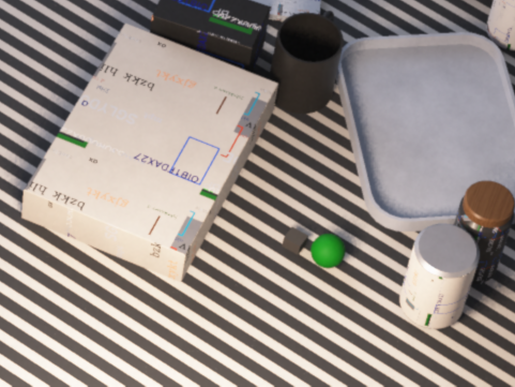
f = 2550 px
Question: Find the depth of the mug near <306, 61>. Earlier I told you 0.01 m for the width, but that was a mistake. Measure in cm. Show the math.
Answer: Real span ≈ 7.9 cm
Opposite edges: (273, 54), (338, 67)
Span in the image = √((338 - 273)² + (67 - 54)²) = 66 px
Distance from the camera = focal length · real span / span in the image = 2550 · 7.9 / 66 = 305.2 cm
